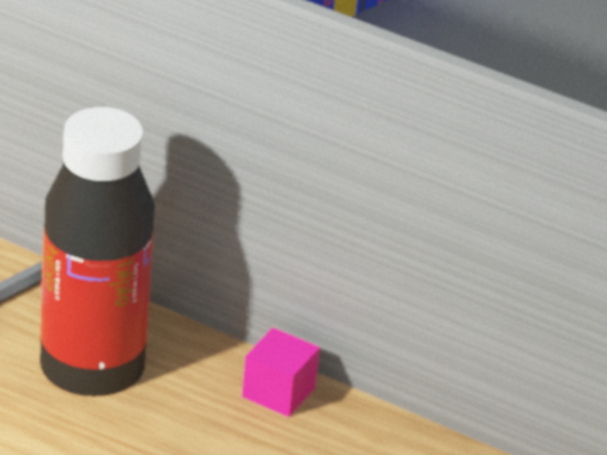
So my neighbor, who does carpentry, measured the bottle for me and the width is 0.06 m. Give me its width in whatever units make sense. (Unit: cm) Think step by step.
Real size ≈ 6.0 cm (as stated)
So the width is 6.0 cm.
